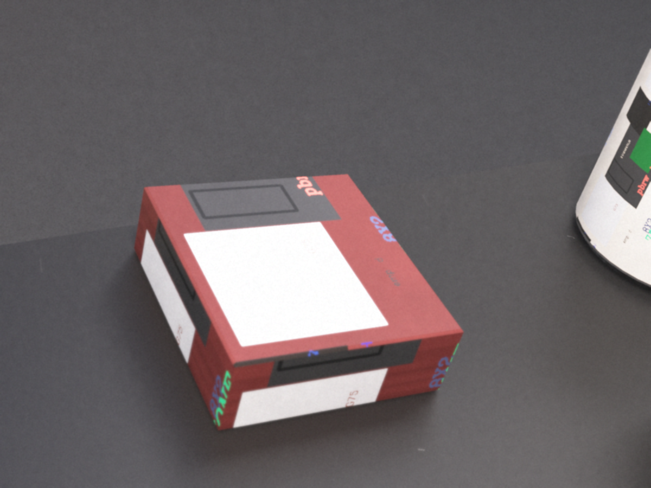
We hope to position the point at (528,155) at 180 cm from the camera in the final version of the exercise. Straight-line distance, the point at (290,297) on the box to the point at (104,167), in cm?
139.7
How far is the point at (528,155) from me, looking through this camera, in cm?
202.1
